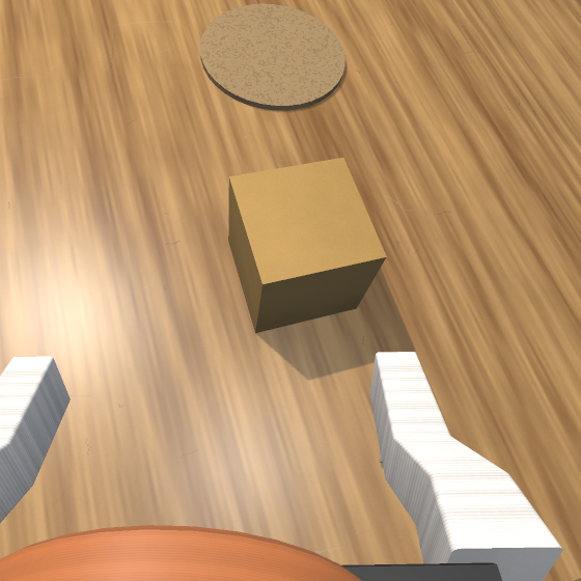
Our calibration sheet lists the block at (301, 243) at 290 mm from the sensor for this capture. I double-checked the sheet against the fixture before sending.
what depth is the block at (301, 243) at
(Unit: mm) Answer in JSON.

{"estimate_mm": 290}

